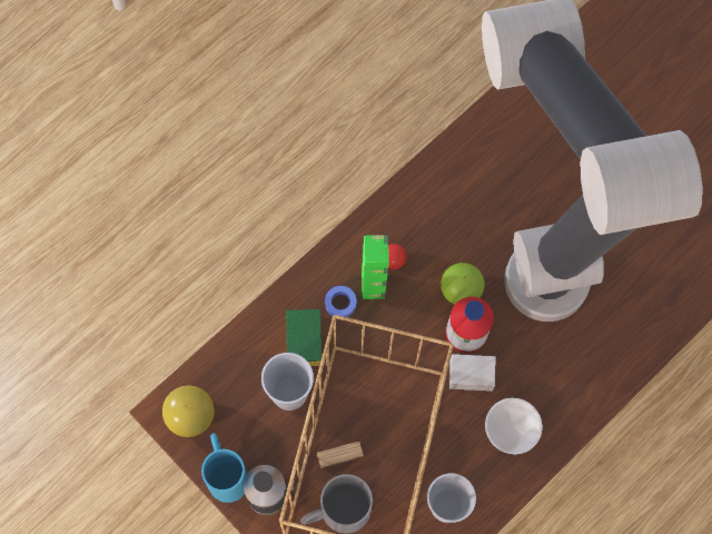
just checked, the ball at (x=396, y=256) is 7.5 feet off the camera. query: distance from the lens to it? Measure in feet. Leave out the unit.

7.5

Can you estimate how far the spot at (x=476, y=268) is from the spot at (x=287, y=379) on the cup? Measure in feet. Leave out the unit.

1.2

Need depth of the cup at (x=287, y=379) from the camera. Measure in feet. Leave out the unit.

7.4

